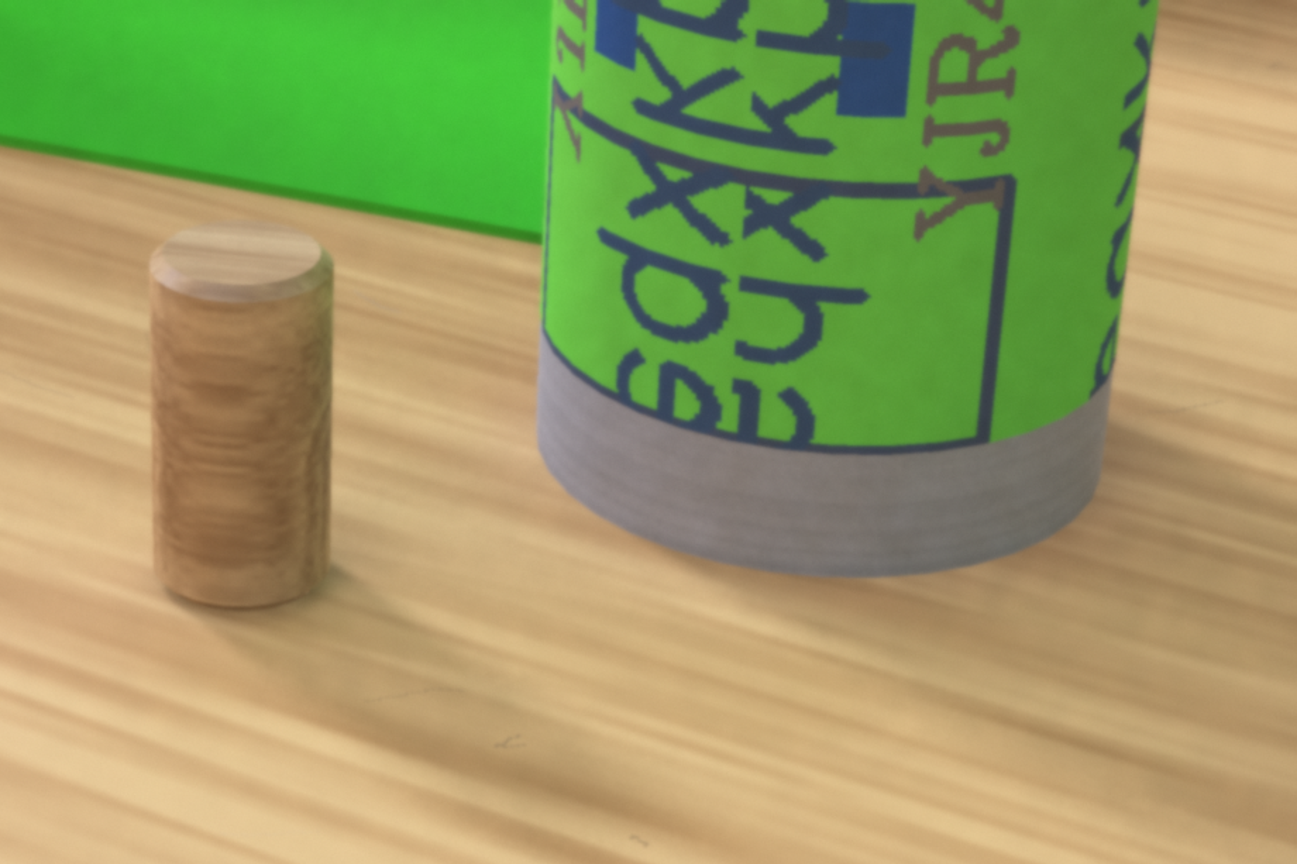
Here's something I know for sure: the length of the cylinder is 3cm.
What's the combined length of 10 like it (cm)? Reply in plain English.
Going by the figure you gave, it's 30 centimeters.

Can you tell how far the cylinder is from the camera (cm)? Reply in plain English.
28.1 centimeters.

